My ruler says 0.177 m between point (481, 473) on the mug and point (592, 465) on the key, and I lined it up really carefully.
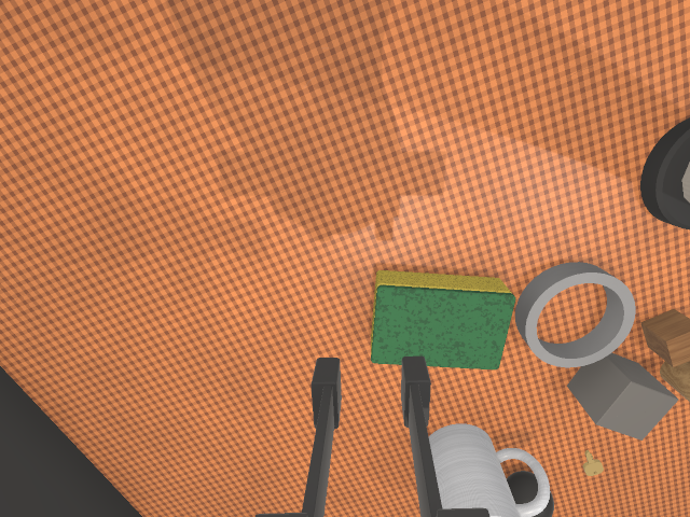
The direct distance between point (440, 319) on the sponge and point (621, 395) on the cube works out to 0.181 m.
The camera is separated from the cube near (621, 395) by 0.296 m.
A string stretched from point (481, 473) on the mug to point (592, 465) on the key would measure 0.177 m.
